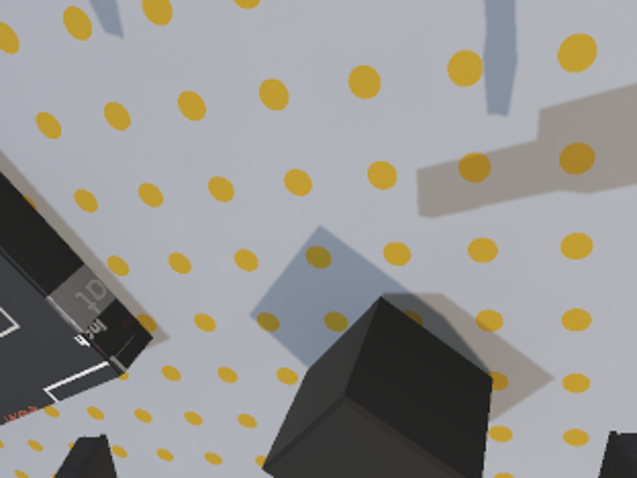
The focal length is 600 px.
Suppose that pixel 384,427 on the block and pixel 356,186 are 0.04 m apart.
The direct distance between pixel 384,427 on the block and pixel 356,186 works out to 0.04 m.
